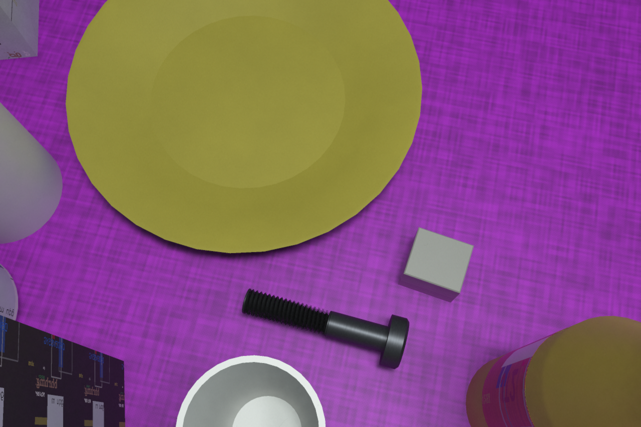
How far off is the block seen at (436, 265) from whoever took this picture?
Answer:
38 cm
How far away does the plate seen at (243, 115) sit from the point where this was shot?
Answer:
44 cm
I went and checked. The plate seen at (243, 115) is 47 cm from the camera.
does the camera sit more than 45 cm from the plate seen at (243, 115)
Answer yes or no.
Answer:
yes
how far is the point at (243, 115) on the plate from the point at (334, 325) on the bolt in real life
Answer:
17 cm
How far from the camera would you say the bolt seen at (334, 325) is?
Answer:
40 cm
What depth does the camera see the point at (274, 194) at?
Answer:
45 cm
